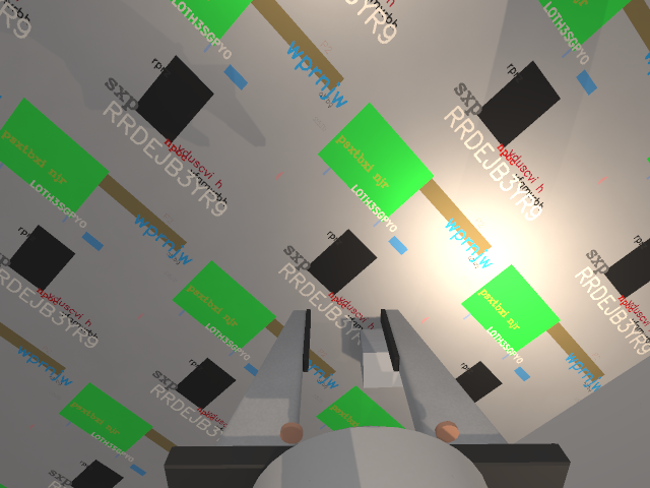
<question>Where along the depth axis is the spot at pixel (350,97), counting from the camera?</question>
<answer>about 27.8 centimeters</answer>
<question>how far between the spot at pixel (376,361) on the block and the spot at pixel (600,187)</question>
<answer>about 22.2 centimeters</answer>
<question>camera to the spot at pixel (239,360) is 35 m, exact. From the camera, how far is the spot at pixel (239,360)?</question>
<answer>35 m can't be right. It looks like about 35.4 centimeters.</answer>
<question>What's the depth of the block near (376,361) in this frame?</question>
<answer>about 31.3 centimeters</answer>
